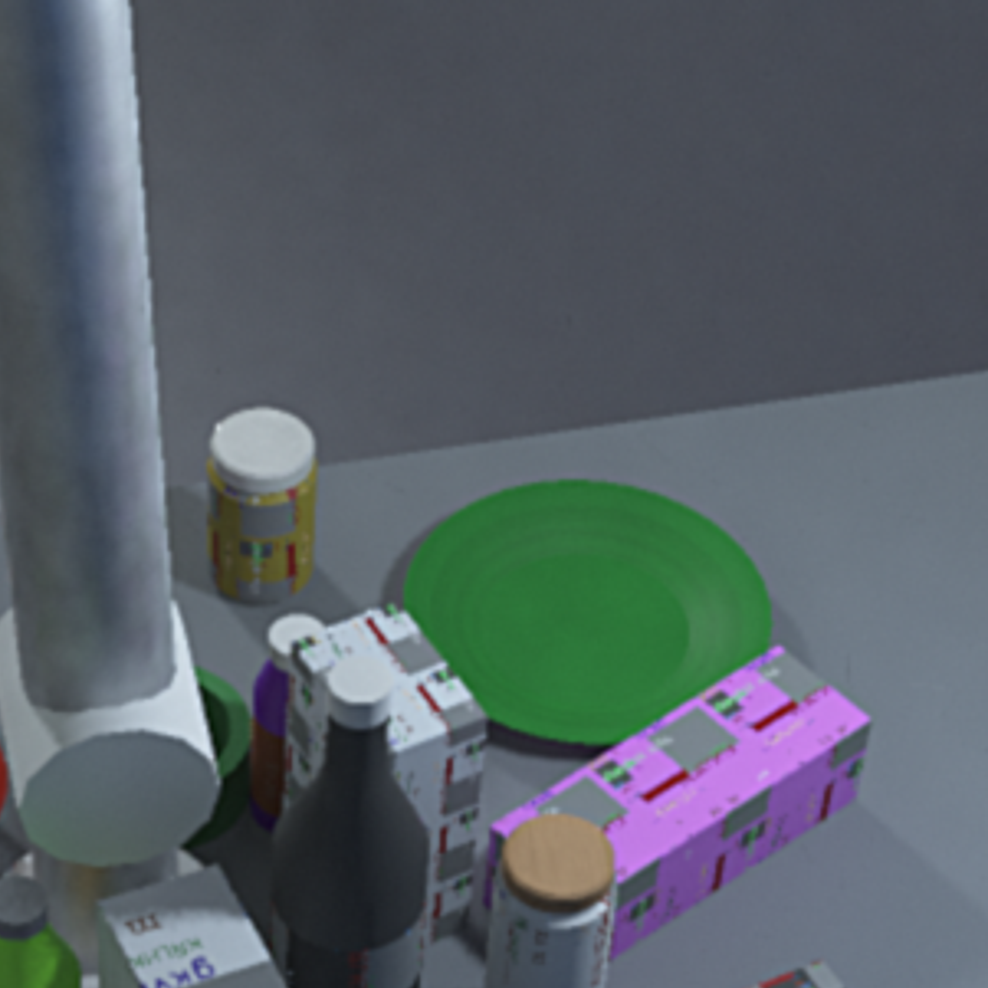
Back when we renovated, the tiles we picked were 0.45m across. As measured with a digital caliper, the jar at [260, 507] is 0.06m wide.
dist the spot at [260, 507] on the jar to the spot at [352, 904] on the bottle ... 0.4m.
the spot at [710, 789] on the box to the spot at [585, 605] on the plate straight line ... 0.21m.
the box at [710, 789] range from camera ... 2.05m.
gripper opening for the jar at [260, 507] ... 0.06m.
